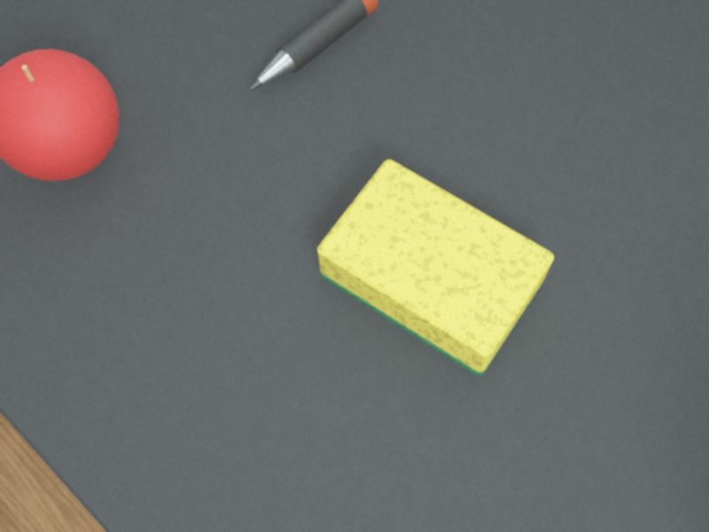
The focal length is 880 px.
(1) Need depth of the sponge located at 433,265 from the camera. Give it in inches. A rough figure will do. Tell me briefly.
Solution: About 17 inches.
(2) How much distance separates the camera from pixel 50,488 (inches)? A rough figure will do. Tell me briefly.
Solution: Looks like 52 inches.
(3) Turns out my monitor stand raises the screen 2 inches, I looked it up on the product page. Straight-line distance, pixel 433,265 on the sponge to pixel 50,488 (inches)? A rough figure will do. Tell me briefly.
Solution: That's roughly 42 inches.
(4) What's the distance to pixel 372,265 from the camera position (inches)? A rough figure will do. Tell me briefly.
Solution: The depth is 17 inches.
